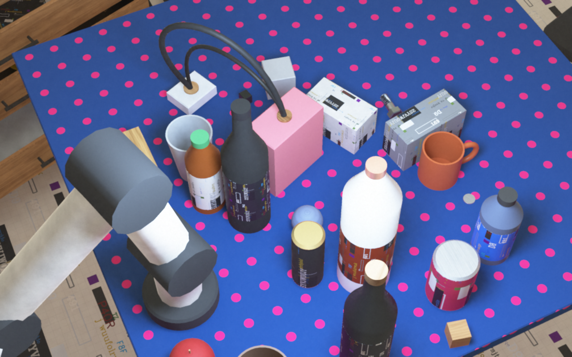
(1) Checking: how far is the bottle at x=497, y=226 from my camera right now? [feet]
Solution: 4.8
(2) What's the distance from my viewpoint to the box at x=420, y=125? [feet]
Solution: 5.3
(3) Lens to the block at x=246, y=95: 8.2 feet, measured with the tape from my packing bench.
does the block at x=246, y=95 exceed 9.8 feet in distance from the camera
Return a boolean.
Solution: False
